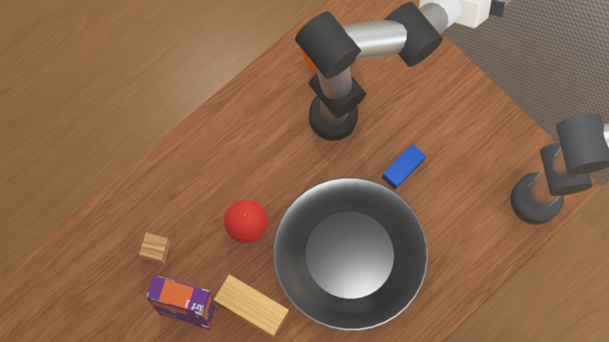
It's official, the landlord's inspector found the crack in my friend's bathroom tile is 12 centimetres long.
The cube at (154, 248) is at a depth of 161 centimetres.
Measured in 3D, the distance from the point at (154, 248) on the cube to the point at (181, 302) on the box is 19 centimetres.
